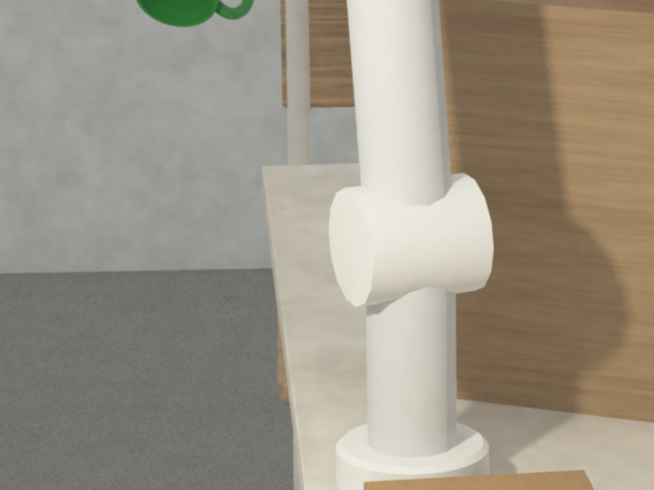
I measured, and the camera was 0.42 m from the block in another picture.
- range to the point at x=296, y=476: 4.13 m
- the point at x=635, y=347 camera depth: 2.74 m
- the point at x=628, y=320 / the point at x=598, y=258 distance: 0.05 m
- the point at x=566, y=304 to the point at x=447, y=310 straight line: 0.21 m
